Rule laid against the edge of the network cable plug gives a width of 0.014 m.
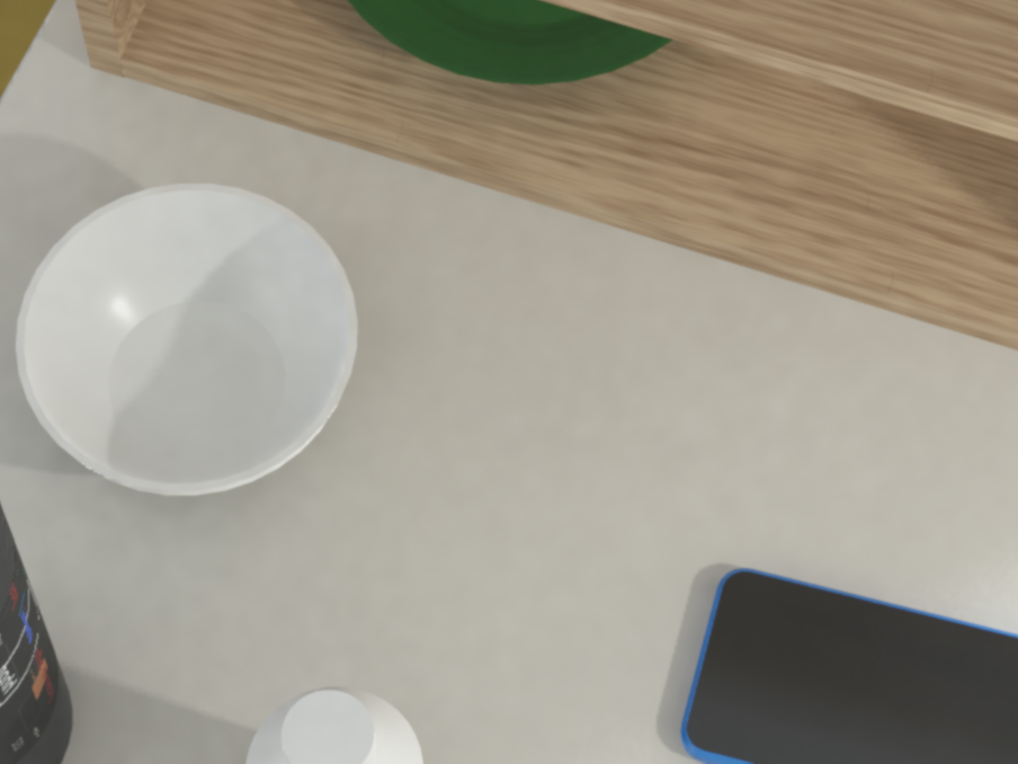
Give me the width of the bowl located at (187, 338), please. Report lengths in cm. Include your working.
Depth ≈ 126.4 cm
Edge pixels: (16, 339), (356, 339)
Size in pixels = 356 − 16 = 340 px
Focal length ≈ 3460 px
Actual size = depth × size in pixels ÷ focal length = 126.4 × 340 ÷ 3460 = 12.4 cm
